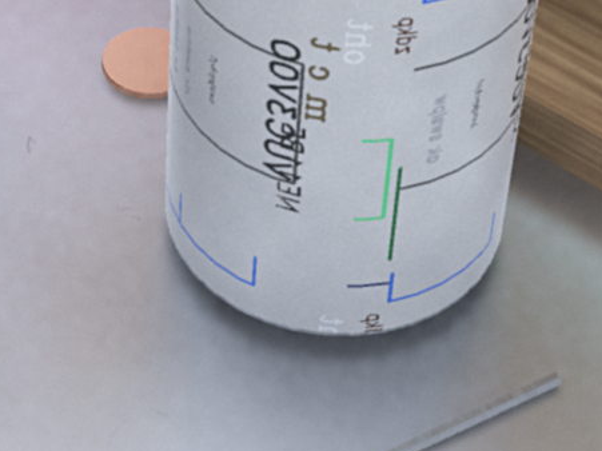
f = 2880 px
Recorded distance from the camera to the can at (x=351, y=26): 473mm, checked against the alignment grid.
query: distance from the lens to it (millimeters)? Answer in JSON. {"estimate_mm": 473}
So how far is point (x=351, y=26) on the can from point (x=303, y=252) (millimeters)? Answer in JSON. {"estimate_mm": 58}
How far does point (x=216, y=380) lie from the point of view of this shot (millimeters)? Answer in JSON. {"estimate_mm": 528}
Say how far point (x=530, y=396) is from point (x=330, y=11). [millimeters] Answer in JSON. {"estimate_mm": 95}
